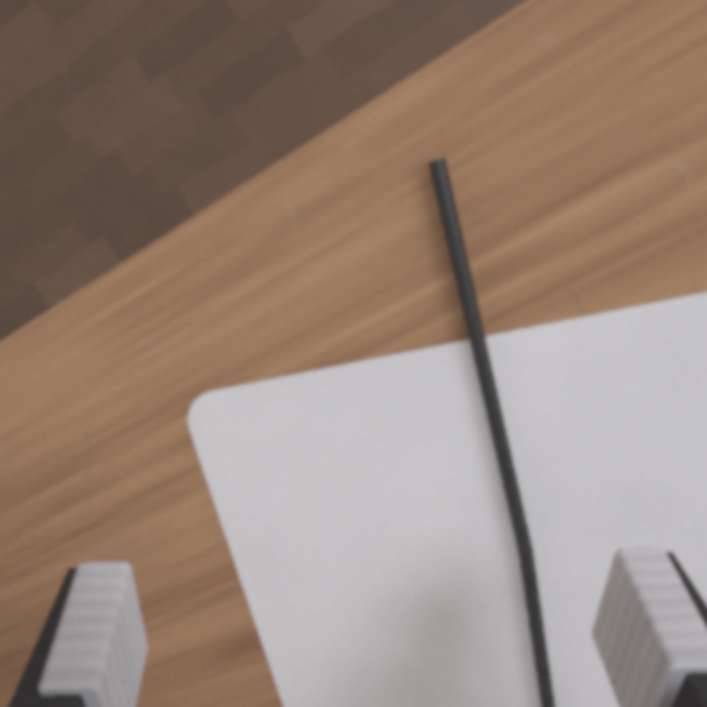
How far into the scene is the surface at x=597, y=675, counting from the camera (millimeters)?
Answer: 179 mm
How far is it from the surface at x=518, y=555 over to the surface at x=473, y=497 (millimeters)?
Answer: 17 mm
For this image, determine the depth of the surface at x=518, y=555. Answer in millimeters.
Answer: 171 mm
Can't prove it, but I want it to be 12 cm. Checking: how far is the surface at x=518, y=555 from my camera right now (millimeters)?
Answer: 171 mm
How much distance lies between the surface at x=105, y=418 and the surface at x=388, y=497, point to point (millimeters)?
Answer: 73 mm
